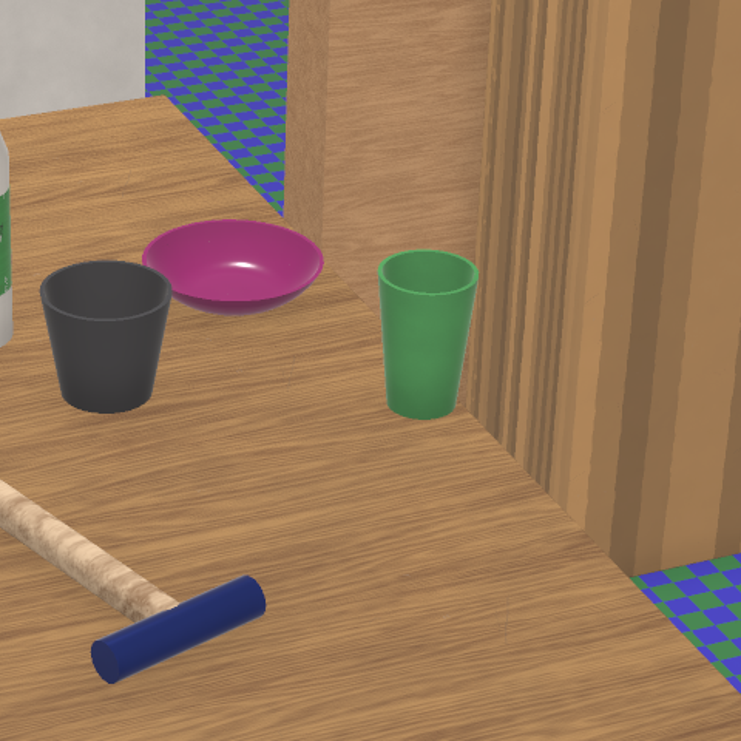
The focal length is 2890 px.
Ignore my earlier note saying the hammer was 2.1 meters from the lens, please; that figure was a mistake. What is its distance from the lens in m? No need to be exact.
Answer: 1.7
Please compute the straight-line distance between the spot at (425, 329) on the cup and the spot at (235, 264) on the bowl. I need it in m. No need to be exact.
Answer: 0.3
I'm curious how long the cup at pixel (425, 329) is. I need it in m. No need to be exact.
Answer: 0.1
